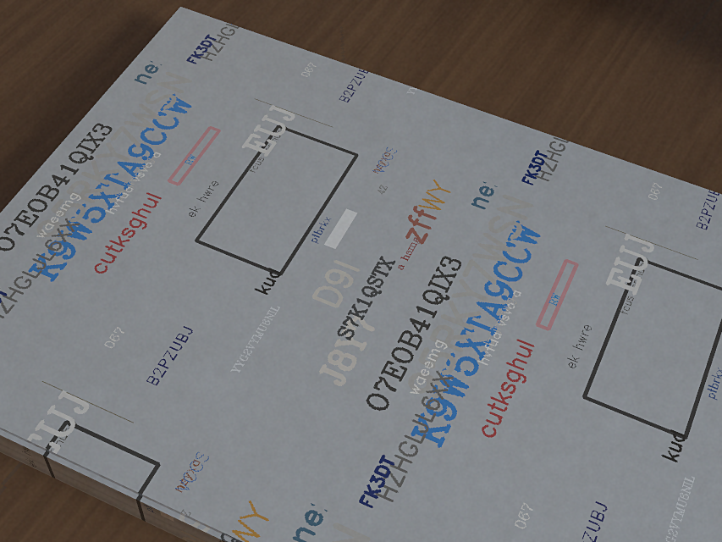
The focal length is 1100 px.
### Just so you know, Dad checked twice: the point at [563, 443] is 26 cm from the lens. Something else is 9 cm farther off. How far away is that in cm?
35 cm

